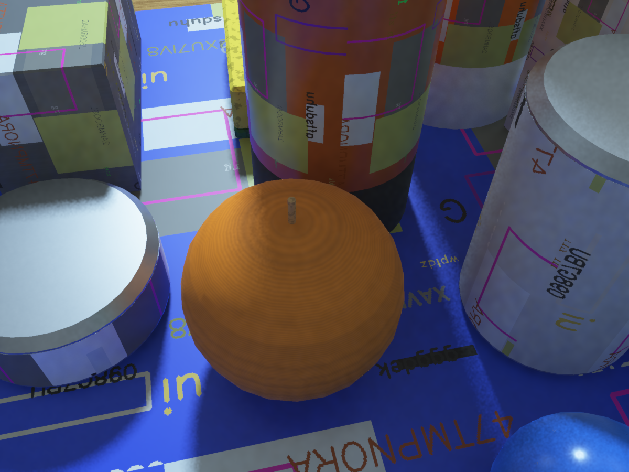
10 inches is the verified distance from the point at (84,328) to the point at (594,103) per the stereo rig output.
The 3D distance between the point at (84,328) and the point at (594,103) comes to 10 inches.
